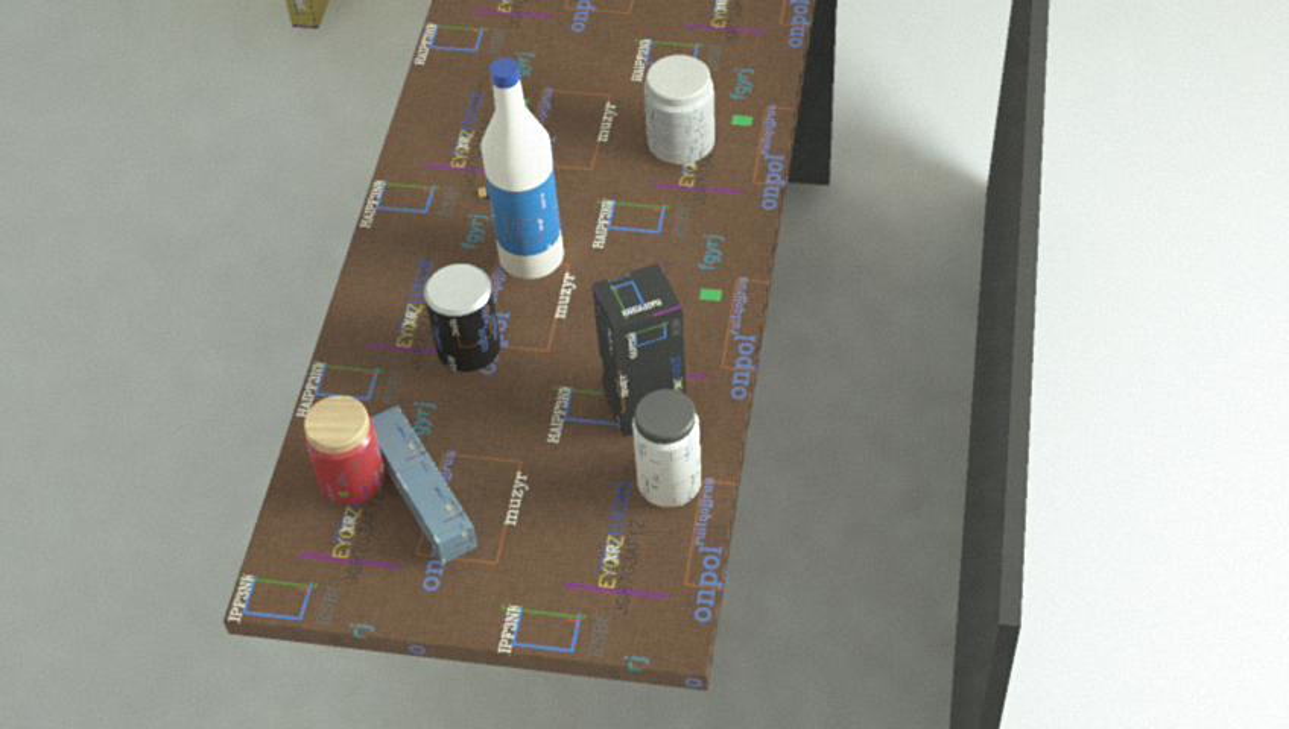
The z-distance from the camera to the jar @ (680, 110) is 7 feet.
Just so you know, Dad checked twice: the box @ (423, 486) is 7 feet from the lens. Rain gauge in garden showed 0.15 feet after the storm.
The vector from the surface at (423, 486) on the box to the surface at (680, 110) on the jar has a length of 2 feet.
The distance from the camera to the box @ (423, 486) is 7 feet.
